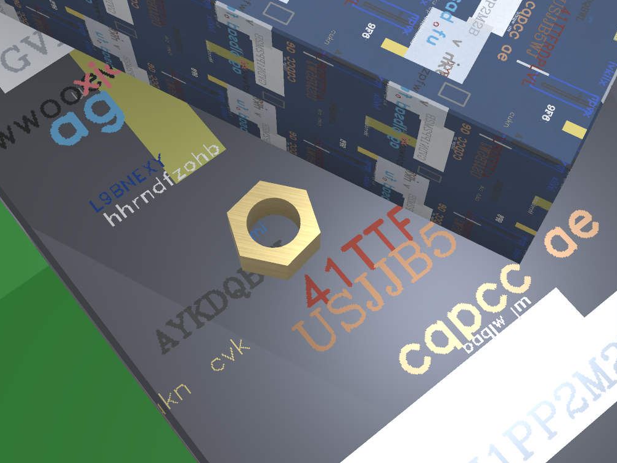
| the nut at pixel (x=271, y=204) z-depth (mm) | 333 |
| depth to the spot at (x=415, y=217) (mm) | 340 |
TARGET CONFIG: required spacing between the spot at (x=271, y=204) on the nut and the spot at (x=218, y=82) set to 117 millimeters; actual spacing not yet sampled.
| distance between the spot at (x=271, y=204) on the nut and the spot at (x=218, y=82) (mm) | 41 |
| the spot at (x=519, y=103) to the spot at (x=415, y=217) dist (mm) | 74 |
